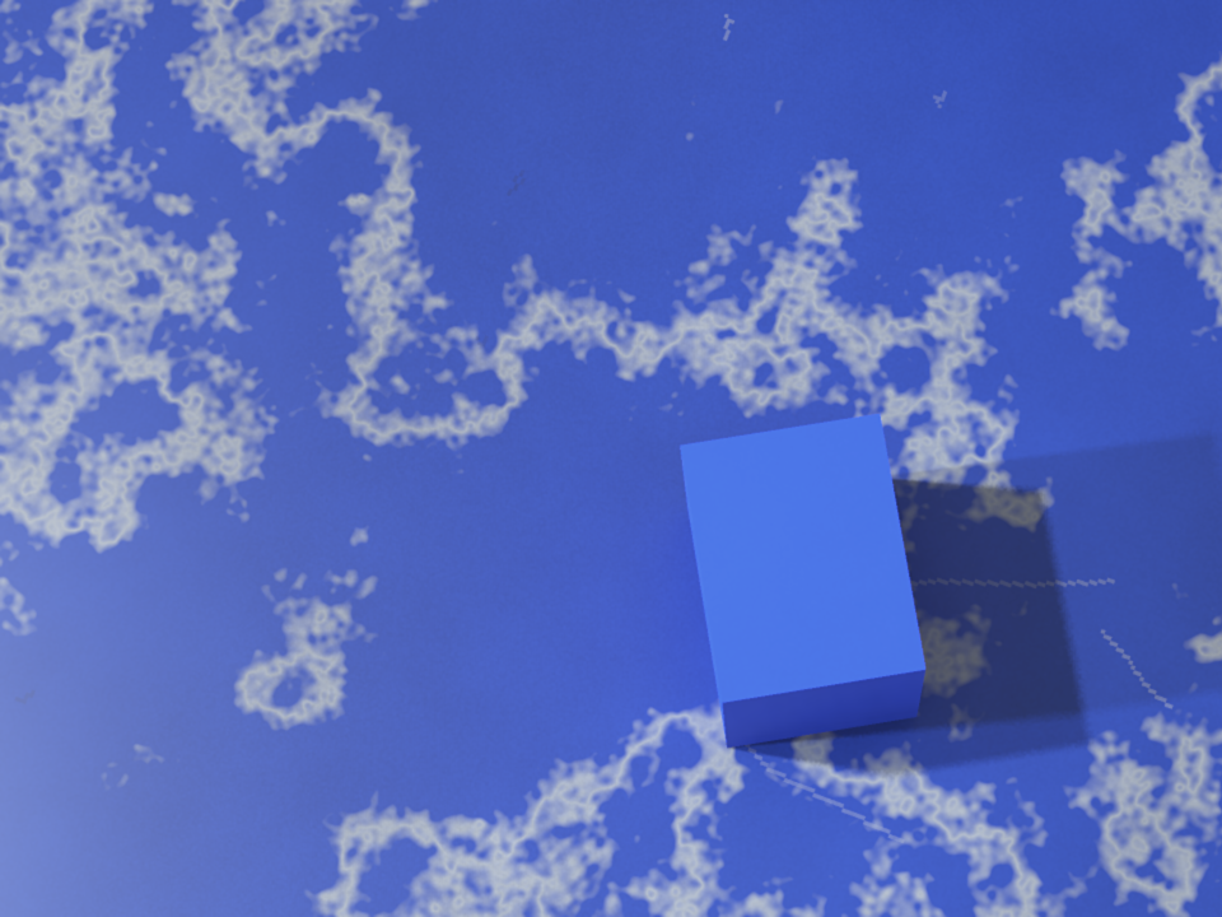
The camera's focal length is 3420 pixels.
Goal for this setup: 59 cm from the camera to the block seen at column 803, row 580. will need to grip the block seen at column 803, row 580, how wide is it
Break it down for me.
Depth ~ 58.5 cm
Edge pixels: (703, 596), (905, 563)
Apparent size = sqrt((905 - 703)**2 + (596 - 563)**2) = 205 px
Actual size = depth * apparent size / focal length = 58.5 * 205 / 3420 = 3.5 cm
